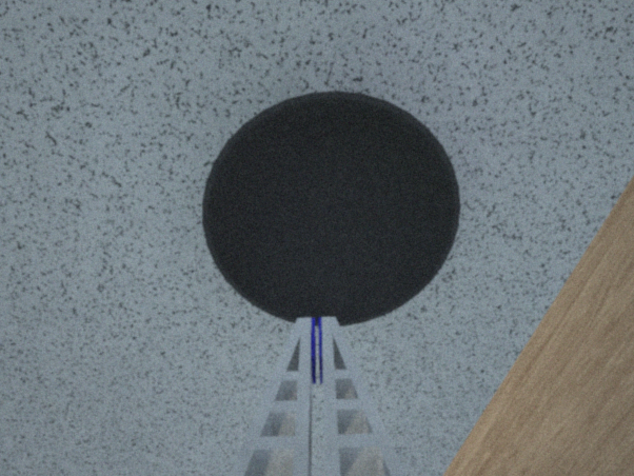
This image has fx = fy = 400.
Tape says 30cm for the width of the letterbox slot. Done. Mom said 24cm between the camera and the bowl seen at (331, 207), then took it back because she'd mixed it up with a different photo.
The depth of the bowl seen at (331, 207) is 26cm.
